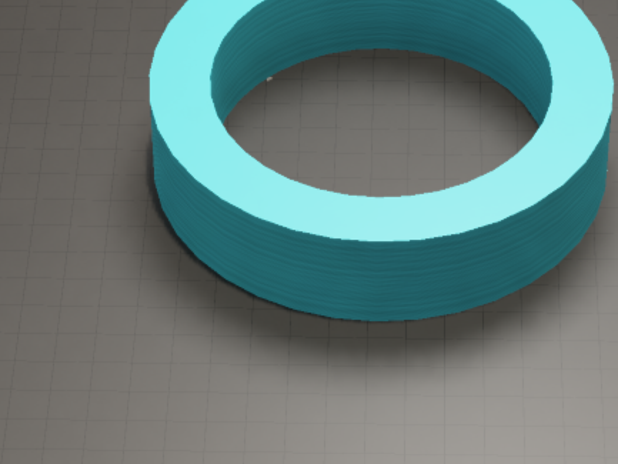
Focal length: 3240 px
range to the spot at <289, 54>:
75 cm.
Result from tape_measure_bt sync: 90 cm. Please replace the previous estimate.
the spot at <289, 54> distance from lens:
90 cm.
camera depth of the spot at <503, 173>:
83 cm.
